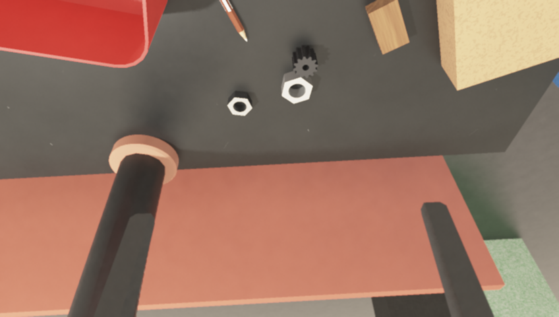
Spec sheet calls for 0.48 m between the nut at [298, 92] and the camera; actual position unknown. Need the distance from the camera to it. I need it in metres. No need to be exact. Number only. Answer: 0.41
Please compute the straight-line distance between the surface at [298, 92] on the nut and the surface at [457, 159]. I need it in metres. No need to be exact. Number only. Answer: 1.42
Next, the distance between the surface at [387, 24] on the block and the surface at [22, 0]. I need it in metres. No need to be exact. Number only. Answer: 0.34
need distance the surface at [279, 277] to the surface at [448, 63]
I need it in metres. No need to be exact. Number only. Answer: 0.41
